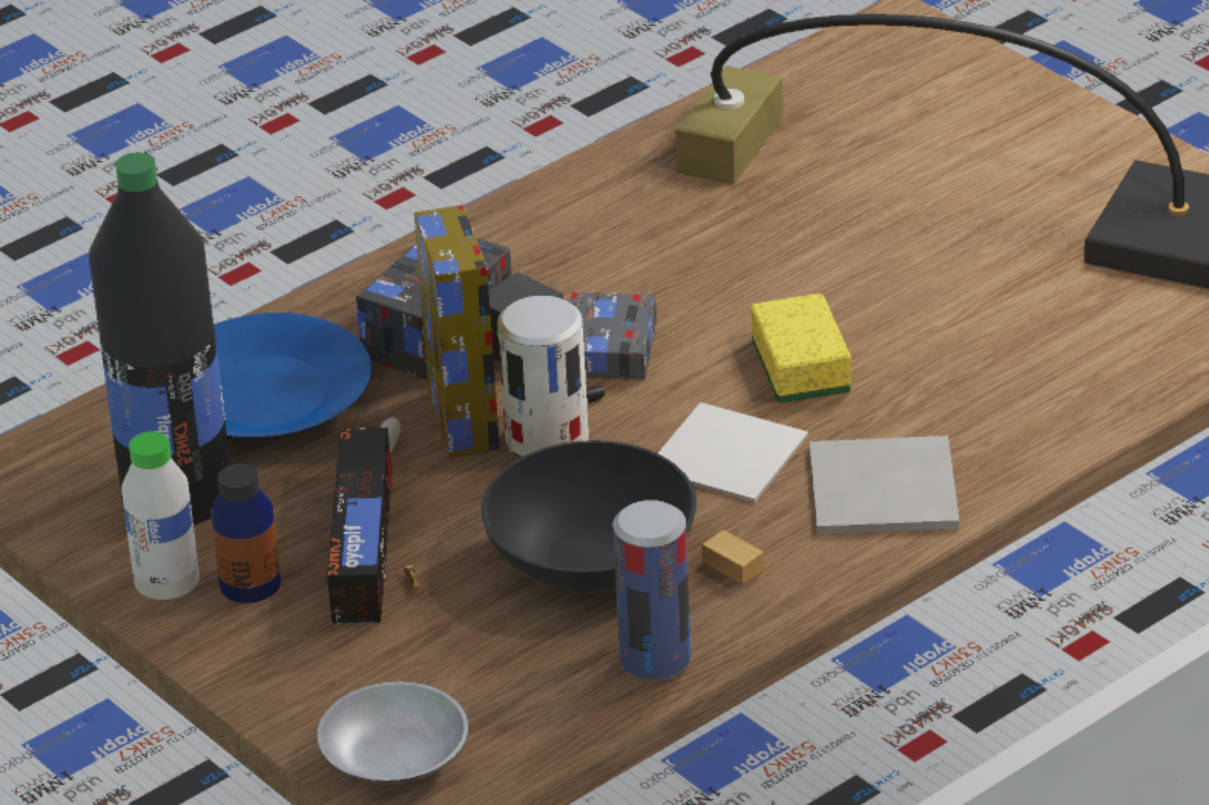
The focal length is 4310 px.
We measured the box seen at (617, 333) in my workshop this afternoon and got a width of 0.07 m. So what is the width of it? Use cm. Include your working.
Real size ~ 7.0 cm (given)
Answer: 7.0 cm
